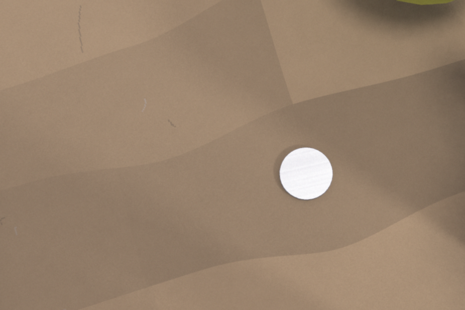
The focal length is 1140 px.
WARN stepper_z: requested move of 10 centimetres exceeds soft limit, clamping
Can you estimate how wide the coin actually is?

1.8 centimetres

